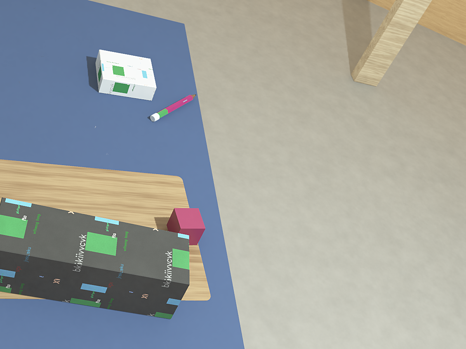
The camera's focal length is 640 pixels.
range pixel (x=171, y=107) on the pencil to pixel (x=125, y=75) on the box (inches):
3.4
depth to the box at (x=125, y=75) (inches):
38.2
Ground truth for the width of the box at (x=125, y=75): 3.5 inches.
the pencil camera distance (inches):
38.8
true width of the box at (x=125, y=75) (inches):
3.5
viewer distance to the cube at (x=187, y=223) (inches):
31.1
